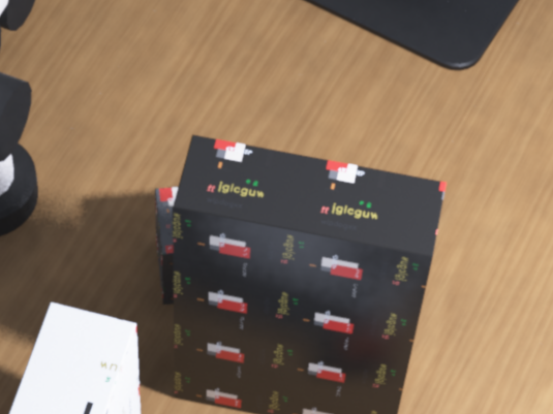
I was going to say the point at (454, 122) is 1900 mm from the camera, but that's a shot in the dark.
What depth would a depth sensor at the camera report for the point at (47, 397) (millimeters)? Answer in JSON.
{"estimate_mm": 1174}
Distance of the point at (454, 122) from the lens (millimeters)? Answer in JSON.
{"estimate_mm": 1689}
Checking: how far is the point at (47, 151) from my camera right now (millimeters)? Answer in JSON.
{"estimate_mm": 1654}
